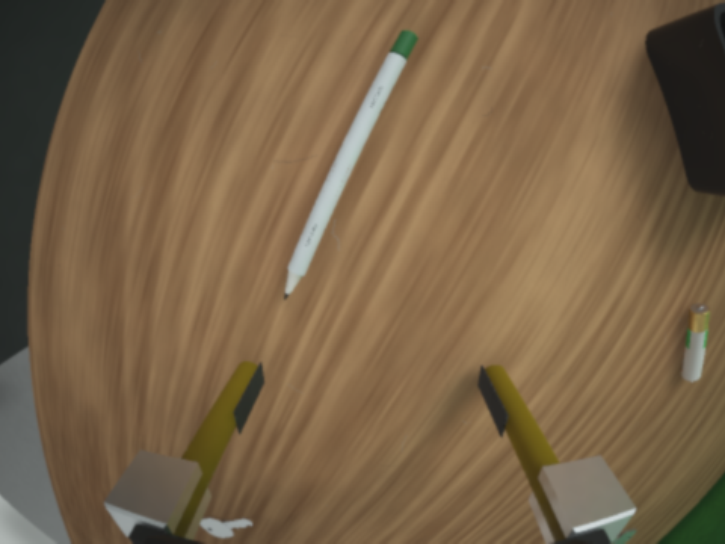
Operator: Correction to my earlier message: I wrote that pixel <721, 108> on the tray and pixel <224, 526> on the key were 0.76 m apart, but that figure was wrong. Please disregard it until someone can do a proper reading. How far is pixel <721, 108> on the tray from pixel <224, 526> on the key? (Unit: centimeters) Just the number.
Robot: 38
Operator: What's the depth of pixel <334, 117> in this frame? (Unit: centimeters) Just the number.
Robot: 13.1
